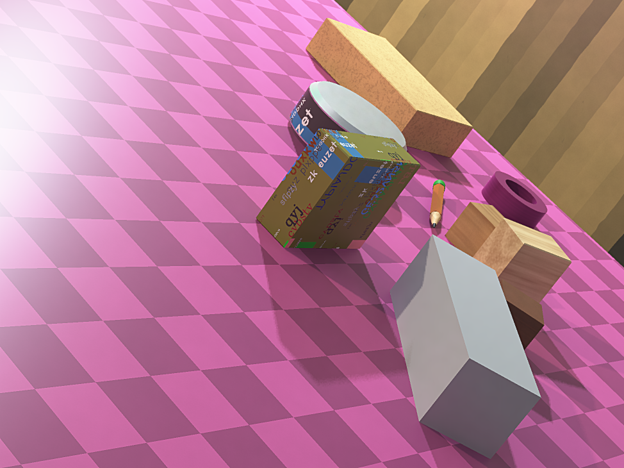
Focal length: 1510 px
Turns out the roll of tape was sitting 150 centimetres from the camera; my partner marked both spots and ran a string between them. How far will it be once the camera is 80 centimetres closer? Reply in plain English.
That would be 70 centimetres.
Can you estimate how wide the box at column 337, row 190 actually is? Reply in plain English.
10.7 centimetres
